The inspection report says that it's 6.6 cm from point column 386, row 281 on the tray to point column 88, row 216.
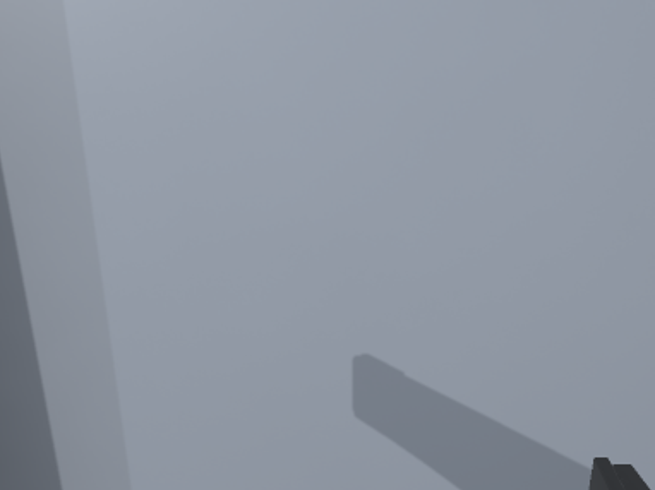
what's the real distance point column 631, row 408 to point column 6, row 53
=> 15.8 cm
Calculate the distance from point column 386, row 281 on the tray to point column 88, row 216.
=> 6.6 cm
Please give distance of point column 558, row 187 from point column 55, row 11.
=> 10.6 cm
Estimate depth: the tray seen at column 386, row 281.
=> 15.8 cm
